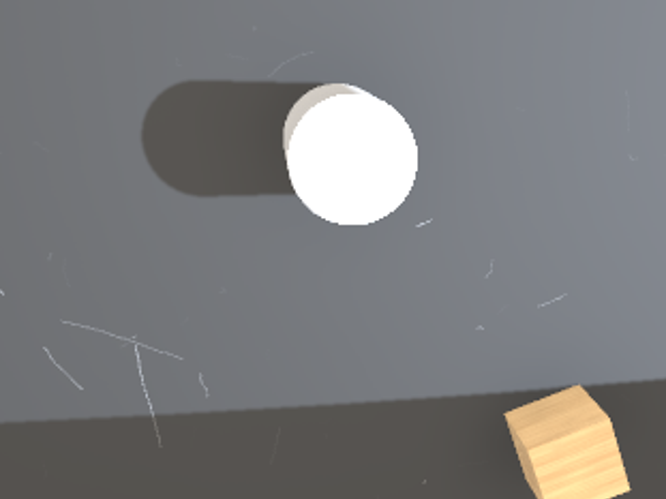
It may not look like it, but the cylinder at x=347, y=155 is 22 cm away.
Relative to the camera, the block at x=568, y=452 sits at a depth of 26.7 cm.
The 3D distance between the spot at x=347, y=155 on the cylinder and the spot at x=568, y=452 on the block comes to 12.4 cm.
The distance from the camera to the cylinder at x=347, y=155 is 22 cm.
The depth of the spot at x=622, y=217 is 28 cm.
